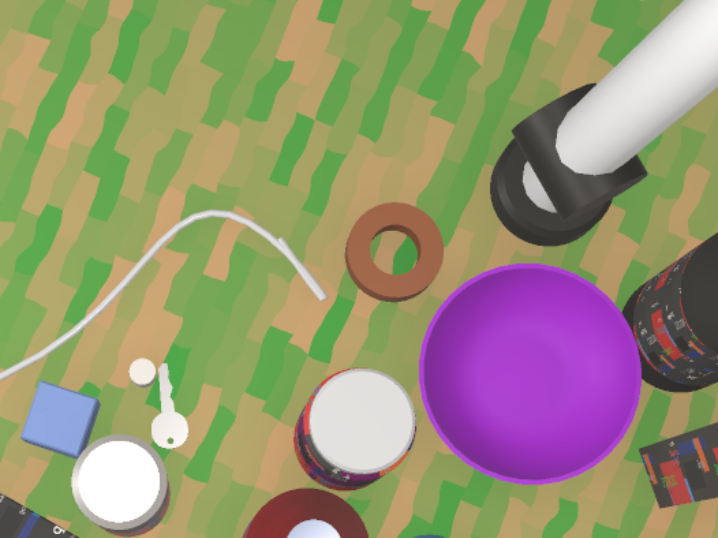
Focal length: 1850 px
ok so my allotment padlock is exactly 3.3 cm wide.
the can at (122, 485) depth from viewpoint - 100.8 cm.
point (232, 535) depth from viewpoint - 114.1 cm.
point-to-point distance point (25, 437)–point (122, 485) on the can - 12.1 cm.
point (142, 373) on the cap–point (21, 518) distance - 12.5 cm.
